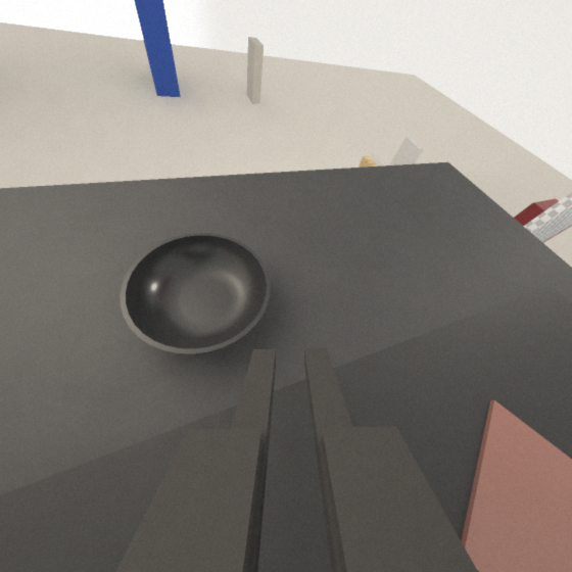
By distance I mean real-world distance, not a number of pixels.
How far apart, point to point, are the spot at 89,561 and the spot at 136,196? around 26.4 centimetres
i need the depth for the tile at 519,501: around 14.7 centimetres
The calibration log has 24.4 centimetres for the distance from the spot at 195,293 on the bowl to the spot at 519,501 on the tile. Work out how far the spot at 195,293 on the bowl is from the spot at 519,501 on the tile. 24.4 centimetres
